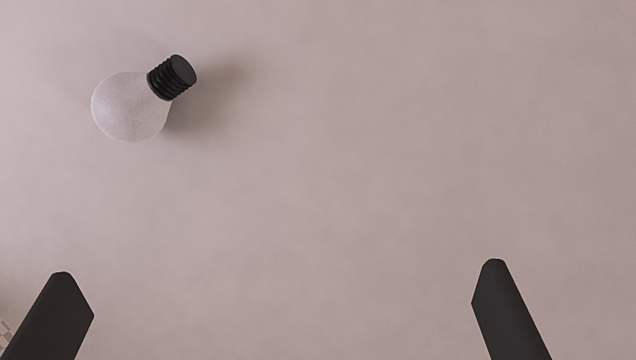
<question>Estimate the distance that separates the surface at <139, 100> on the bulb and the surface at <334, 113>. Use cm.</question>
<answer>~9 centimetres</answer>
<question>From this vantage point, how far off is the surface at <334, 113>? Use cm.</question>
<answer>~22 centimetres</answer>
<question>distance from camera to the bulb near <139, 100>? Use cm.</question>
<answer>~20 centimetres</answer>
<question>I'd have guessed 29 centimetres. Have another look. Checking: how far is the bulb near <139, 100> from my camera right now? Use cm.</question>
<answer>~20 centimetres</answer>
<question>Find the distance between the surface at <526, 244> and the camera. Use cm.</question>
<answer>~22 centimetres</answer>
